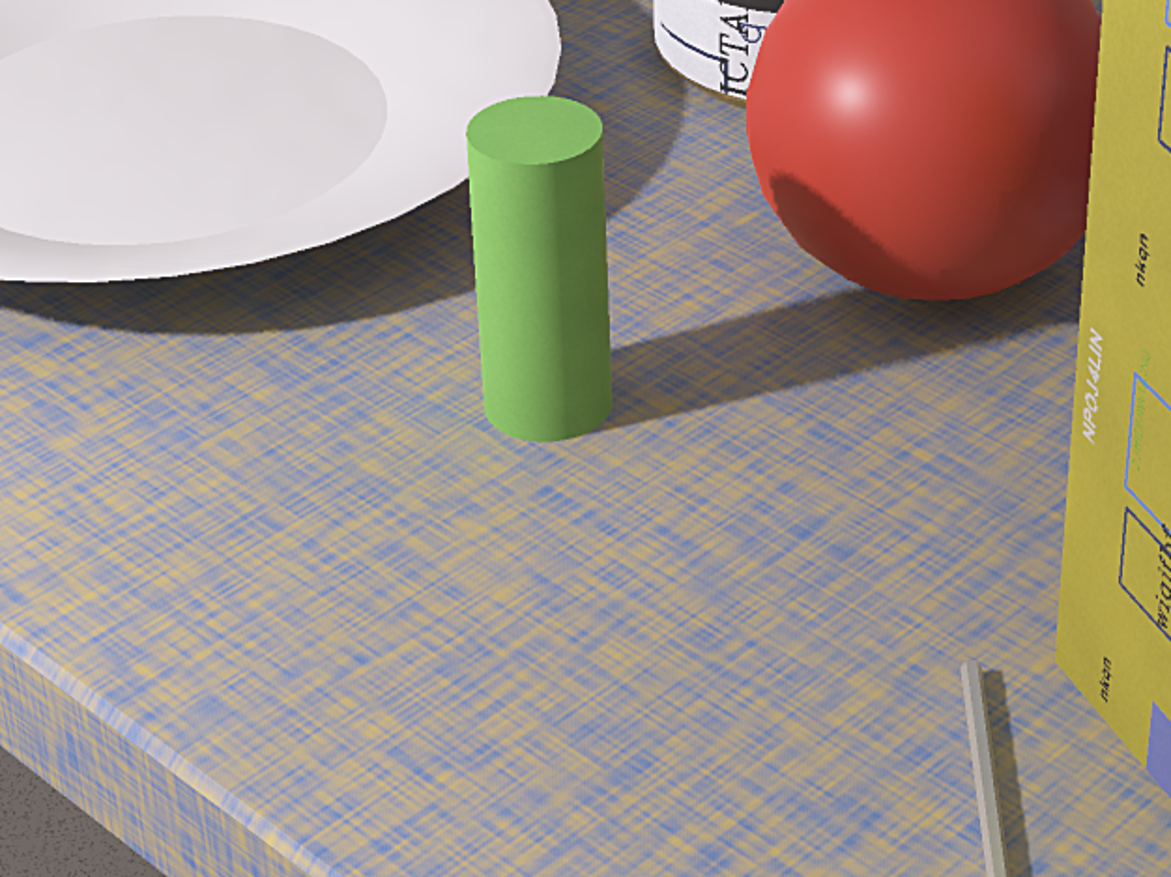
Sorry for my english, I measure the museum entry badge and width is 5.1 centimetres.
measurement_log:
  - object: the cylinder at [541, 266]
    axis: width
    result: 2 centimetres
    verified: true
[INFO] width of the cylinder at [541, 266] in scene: 2 centimetres
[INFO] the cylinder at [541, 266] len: 5.4 centimetres
